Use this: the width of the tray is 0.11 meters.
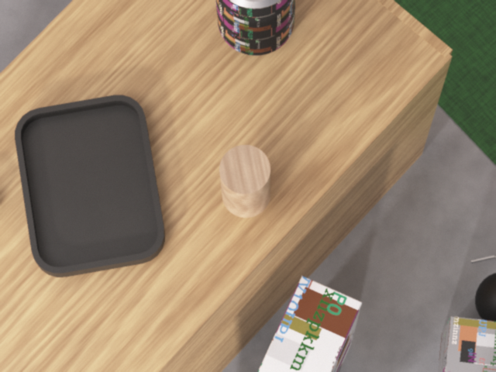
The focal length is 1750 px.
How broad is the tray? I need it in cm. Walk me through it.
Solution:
Actual span ~ 11.0 cm, as given
Answer: 11.0 cm
